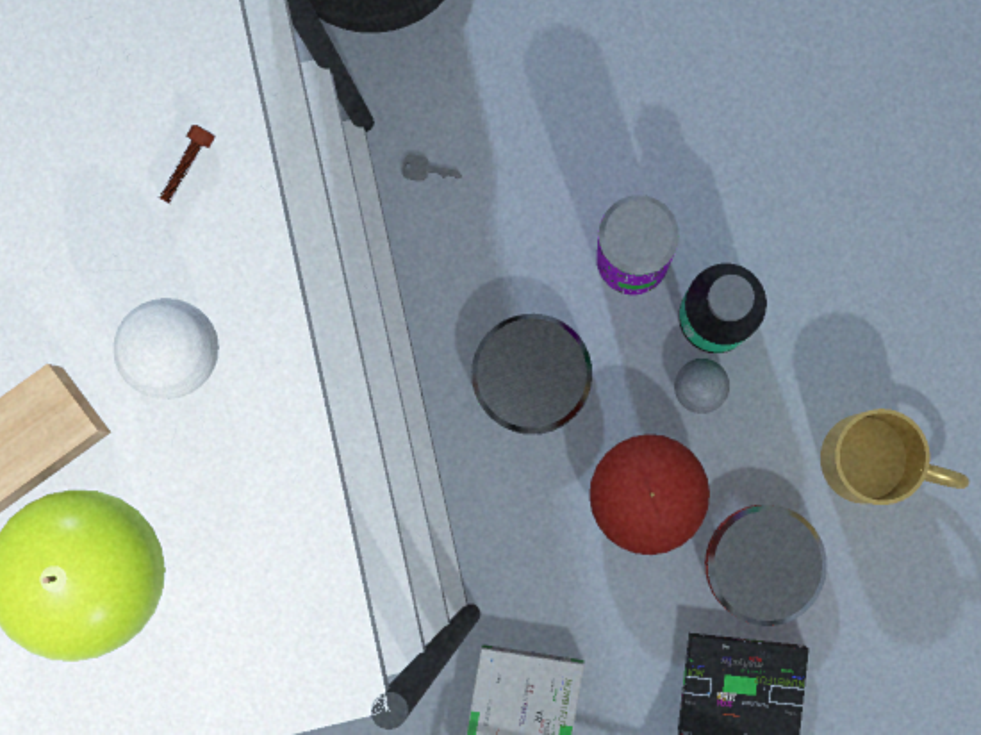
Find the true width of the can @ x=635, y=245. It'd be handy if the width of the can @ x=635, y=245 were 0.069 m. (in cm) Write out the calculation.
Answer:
Depth ≈ 117.6 cm
Edge pixels: (599, 232), (672, 257)
Size in the image = sqrt((672 - 599)^2 + (257 - 232)^2) = 77 px
Focal length ≈ 1790 px
Actual size = depth * size in the image / focal length = 117.6 * 77 / 1790 = 5.1 cm
